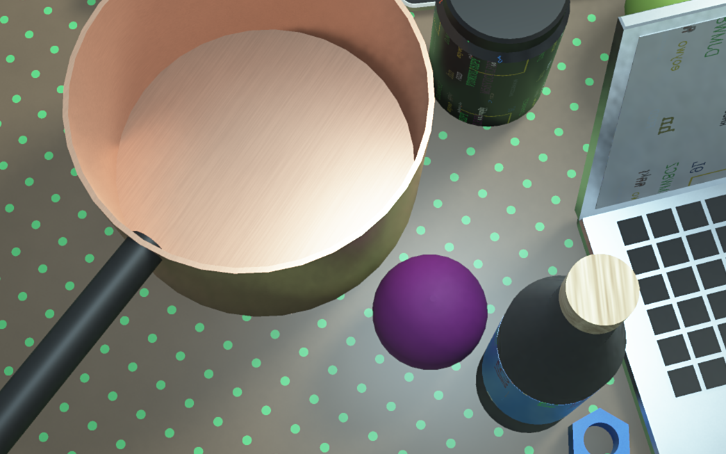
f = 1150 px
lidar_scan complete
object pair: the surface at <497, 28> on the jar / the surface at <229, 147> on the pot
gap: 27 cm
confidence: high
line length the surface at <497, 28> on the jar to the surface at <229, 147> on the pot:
27 cm
